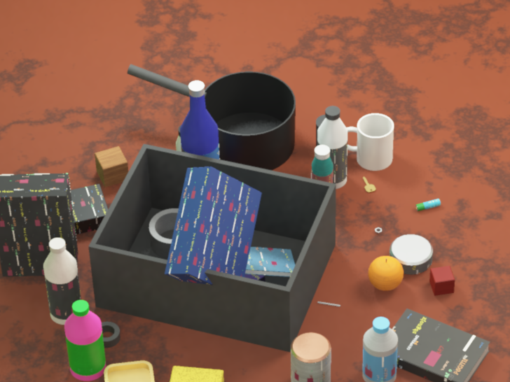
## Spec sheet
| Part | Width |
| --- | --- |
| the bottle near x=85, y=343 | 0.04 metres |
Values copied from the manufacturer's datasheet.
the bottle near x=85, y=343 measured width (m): 0.04
